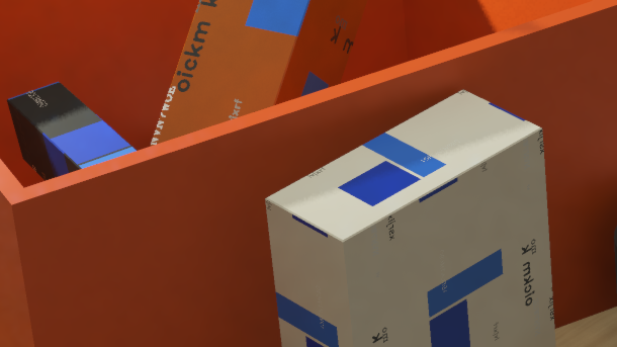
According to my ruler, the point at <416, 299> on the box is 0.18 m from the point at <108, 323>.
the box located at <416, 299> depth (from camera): 1.93 m
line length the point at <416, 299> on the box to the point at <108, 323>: 0.18 m
